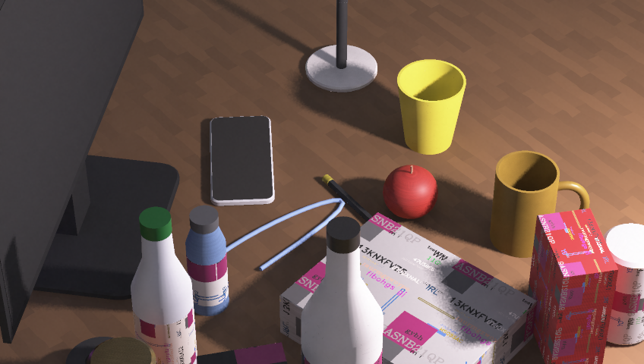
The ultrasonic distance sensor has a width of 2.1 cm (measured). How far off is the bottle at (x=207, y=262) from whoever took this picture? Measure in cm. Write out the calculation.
True size: about 4.1 cm
Edges: (187, 261), (226, 259)
Size in the image = sqrt((226 - 187)^2 + (261 - 259)^2) = 39 px
Focal length: about 1680 px
Distance from the camera = focal length * true size / size in the image = 1680 * 4.1 / 39 = 176.6 cm
